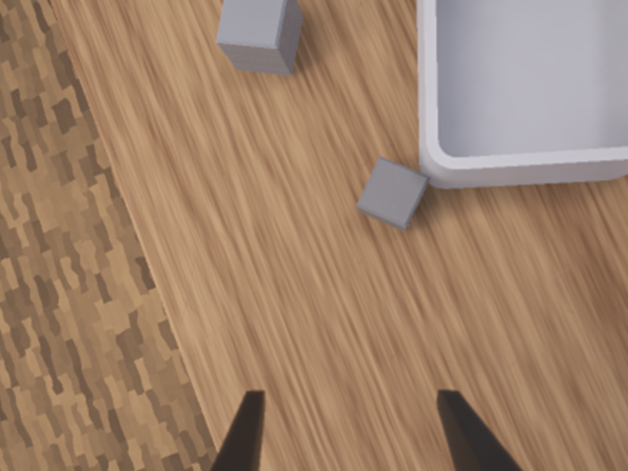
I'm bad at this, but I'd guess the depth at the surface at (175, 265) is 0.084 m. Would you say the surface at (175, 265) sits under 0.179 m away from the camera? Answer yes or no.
No
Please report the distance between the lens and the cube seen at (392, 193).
0.204 m
